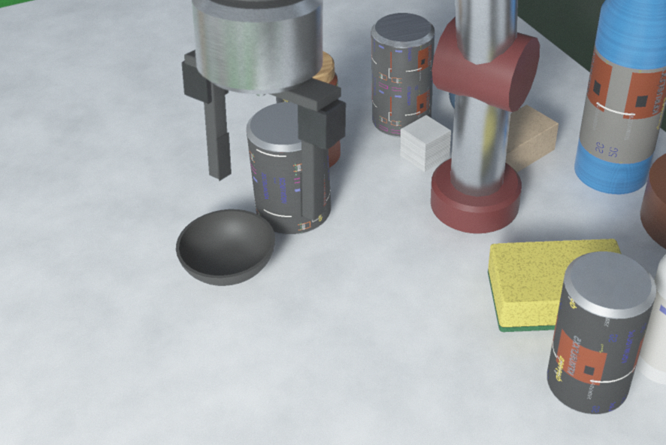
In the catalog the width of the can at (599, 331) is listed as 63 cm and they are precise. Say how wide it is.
I think there's been a mix-up: it looks like 63 mm, not 63 cm.

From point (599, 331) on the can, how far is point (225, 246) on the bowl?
around 369 mm

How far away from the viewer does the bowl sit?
around 856 mm

